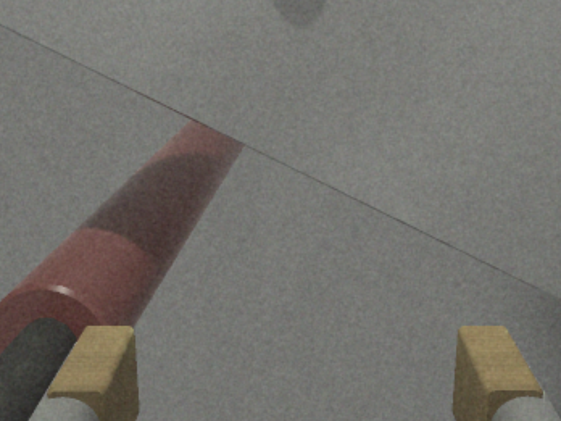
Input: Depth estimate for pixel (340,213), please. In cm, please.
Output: 129 cm
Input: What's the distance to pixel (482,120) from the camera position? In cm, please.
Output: 43 cm
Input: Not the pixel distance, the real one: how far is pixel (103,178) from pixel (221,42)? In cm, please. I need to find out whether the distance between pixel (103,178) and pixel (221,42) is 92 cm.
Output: 93 cm
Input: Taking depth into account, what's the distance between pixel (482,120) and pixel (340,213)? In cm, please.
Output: 86 cm
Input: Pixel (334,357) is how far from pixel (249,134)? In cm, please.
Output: 101 cm
